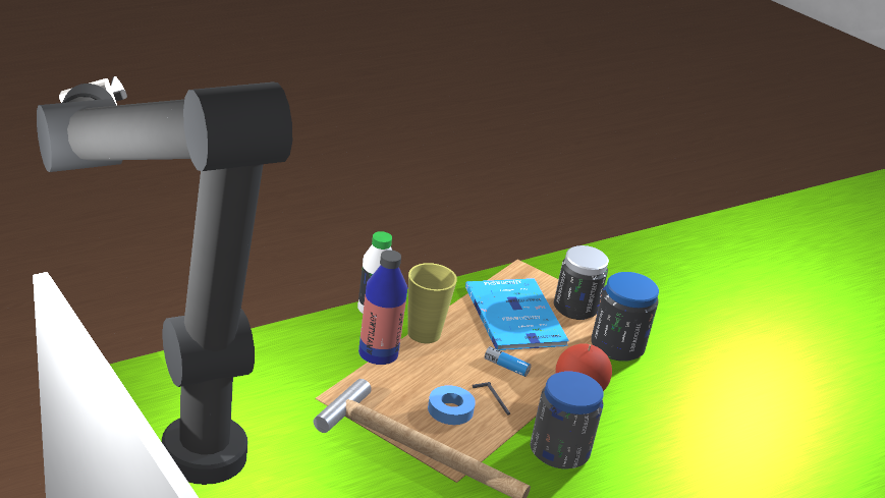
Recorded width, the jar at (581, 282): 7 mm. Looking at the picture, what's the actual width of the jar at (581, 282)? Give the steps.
7 mm can't be right, so I'll go by the picture.
Distance: about 218.4 cm
Edges: (559, 277), (603, 287)
Size in the image = sqrt((603 - 559)^2 + (287 - 277)^2) = 45 px
Focal length: about 1380 px
Physical size = distance * size in the image / focal length = 218.4 * 45 / 1380 = 7.1 cm
